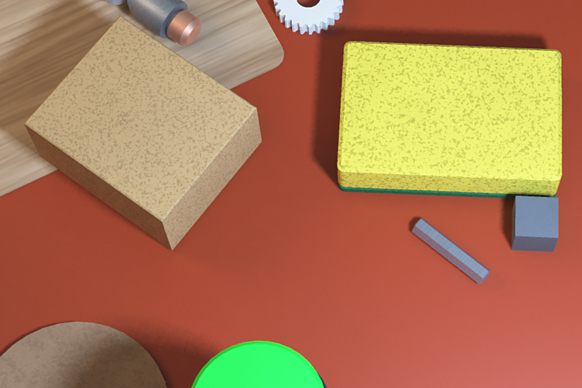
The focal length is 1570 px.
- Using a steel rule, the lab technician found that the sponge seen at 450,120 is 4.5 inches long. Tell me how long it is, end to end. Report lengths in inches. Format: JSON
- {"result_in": 4.5}
